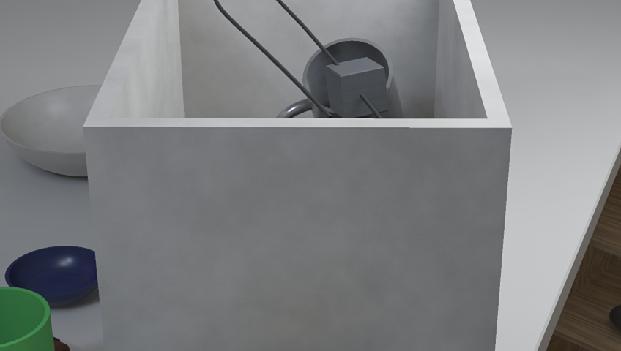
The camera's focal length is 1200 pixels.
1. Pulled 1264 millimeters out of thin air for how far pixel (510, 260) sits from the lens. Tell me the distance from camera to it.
Looks like 1019 millimeters.
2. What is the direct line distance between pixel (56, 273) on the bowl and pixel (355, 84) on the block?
300 millimeters or so.
